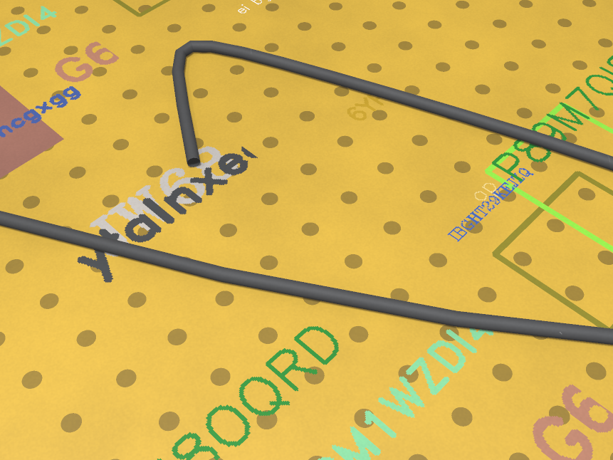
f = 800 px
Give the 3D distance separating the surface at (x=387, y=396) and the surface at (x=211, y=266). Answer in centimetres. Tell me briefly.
Around 6.4cm.
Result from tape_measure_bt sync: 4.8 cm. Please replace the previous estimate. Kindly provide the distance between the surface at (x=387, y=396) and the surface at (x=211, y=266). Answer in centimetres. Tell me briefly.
4.8cm, going by the figure you gave.
